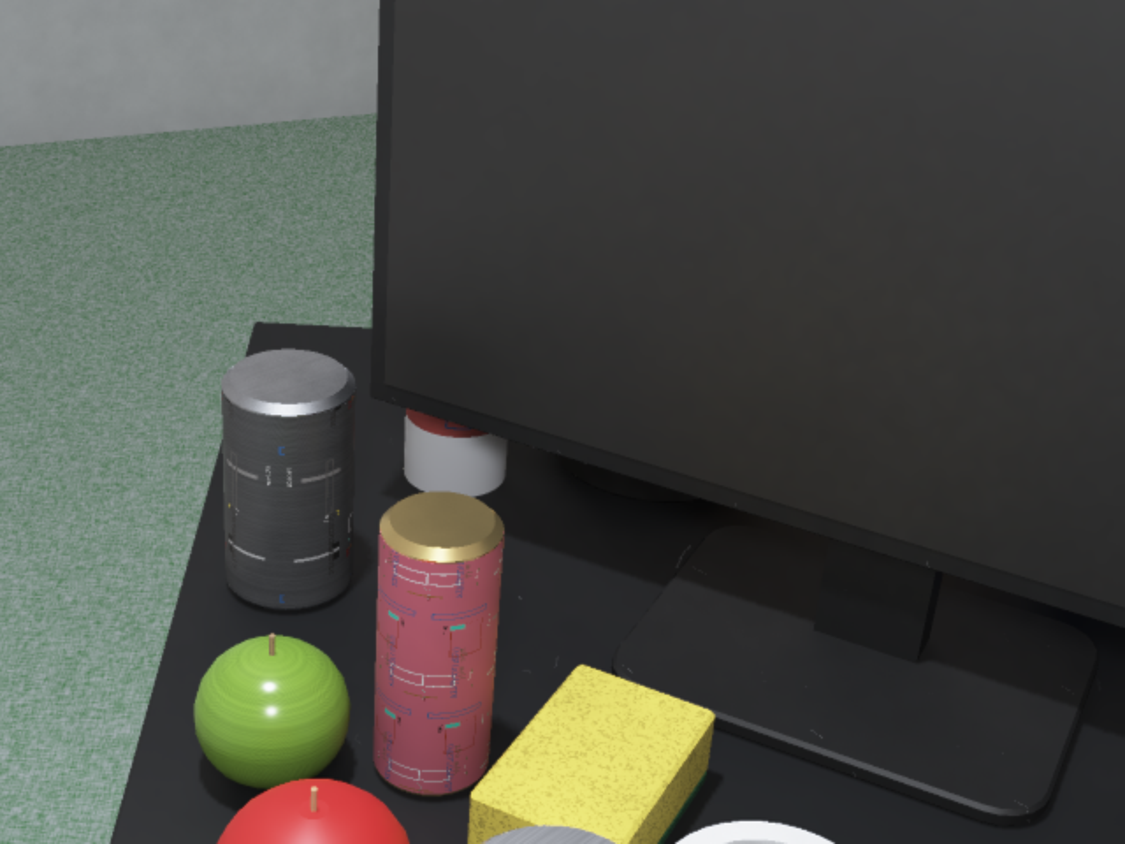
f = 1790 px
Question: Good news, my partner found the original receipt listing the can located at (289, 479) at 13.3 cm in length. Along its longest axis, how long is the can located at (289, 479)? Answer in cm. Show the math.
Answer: Real span ≈ 13.3 cm (as stated)
So the length is 13.3 cm.
